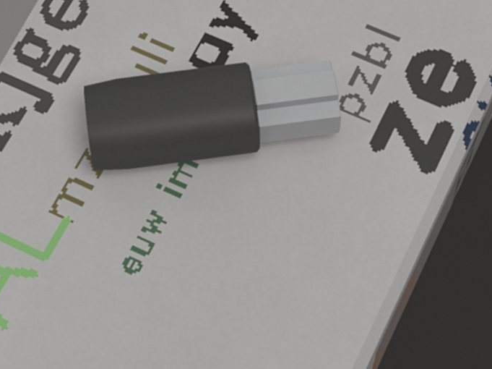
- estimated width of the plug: 1.6 centimeters
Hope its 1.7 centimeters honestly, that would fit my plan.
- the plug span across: 1.6 centimeters
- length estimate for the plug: 4.5 centimeters
